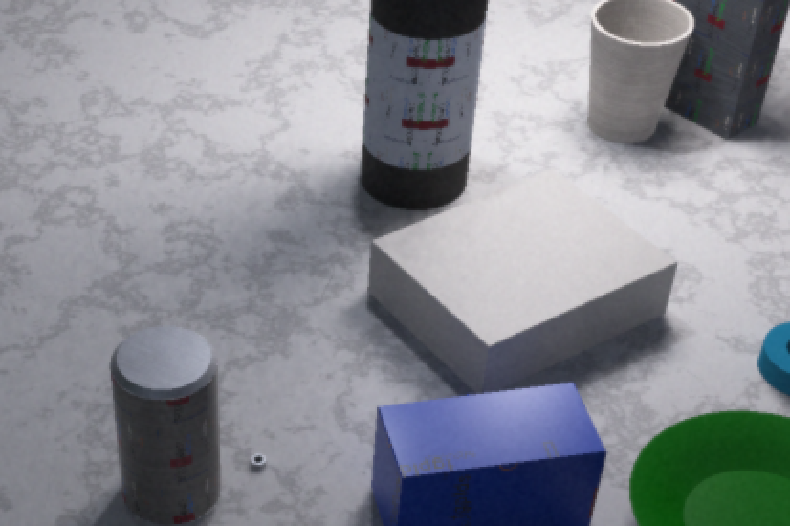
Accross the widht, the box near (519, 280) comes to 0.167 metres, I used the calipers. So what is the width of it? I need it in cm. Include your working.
True size = 16.7 cm (as stated)
Answer: 16.7 cm
